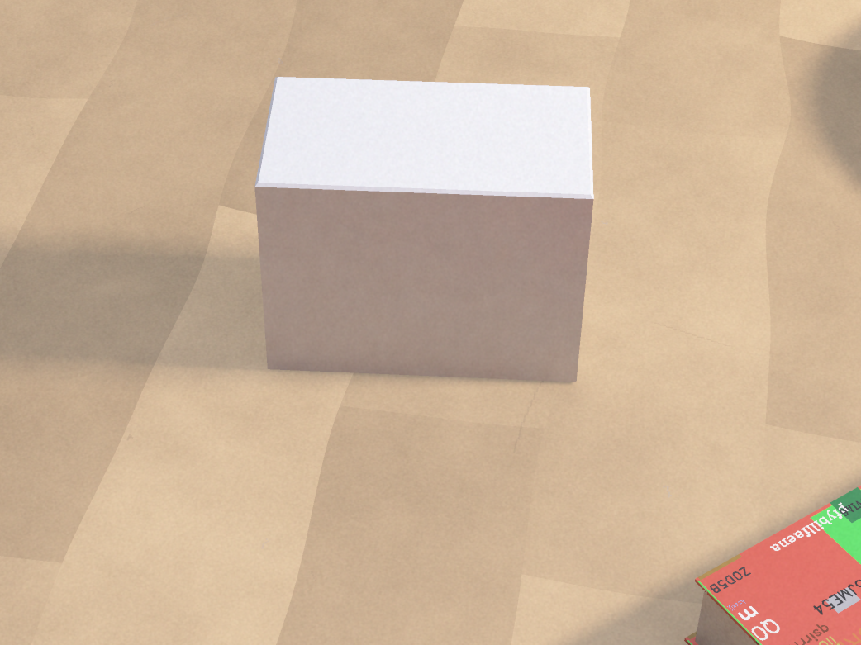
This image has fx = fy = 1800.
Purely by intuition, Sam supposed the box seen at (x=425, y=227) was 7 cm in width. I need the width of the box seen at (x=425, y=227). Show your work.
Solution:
Depth ≈ 46.1 cm
Endpoints: (257, 221), (589, 234)
Span in the image = √((589 - 257)² + (234 - 221)²) = 332 px
True span = depth × span in the image / focal length = 46.1 × 332 / 1800 = 8.5 cm
